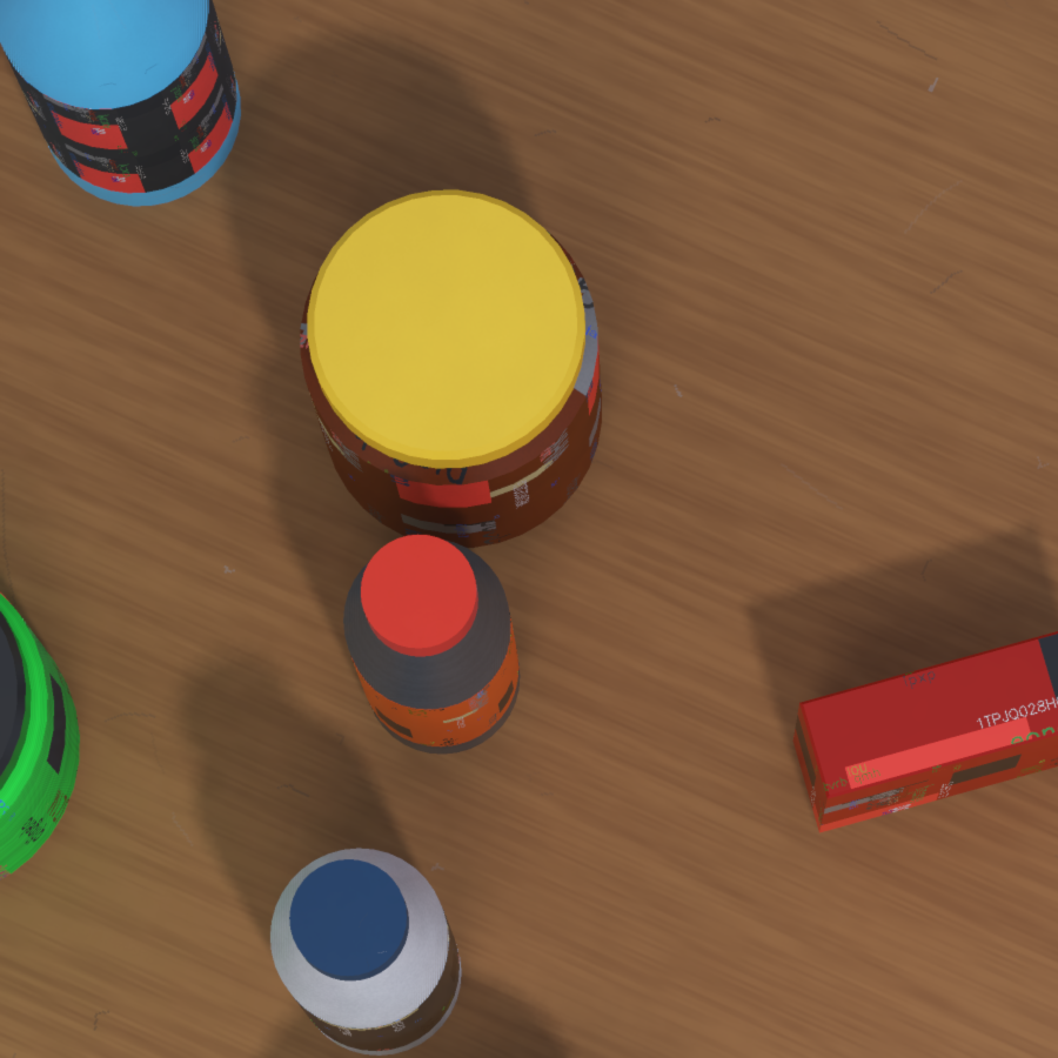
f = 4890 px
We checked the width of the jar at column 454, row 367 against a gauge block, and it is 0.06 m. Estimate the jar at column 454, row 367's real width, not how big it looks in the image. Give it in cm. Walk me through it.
Physical size ≈ 6.0 cm (your figure)
So the width is 6.0 cm.
